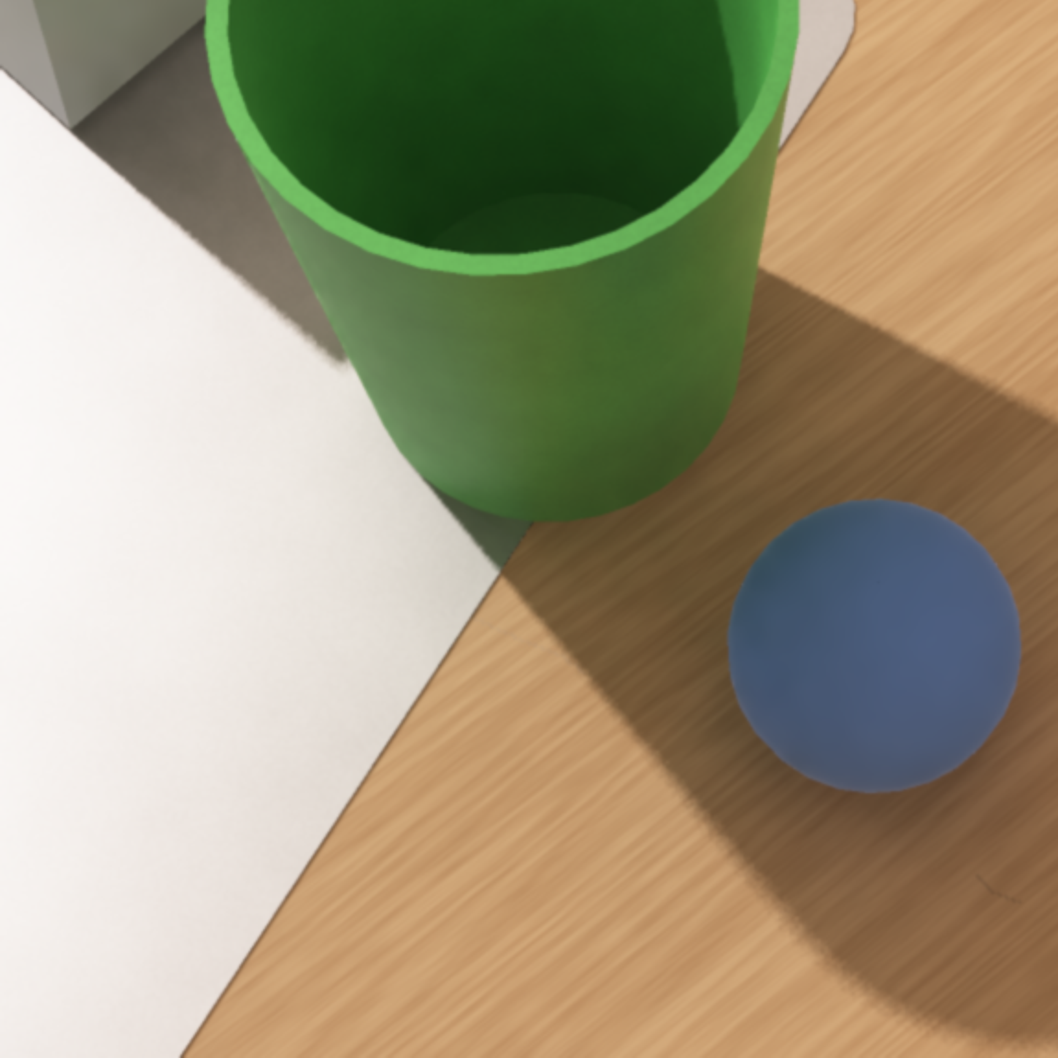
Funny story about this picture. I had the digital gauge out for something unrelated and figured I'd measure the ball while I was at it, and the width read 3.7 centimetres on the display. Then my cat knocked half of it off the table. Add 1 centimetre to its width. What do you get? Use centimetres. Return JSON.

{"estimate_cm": 4.7}

